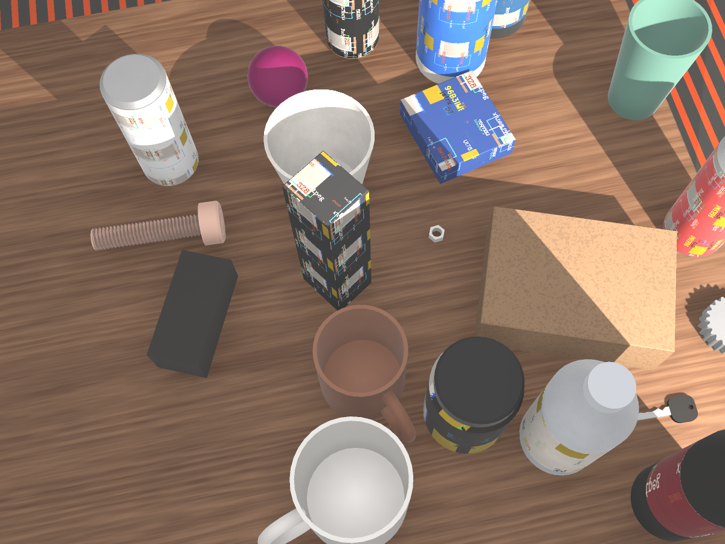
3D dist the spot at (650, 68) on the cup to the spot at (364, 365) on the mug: 35cm
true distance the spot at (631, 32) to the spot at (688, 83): 114.1cm
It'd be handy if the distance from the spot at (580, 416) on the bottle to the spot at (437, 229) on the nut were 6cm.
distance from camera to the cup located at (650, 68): 69.3cm
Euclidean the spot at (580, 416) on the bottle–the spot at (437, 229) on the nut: 25.1cm
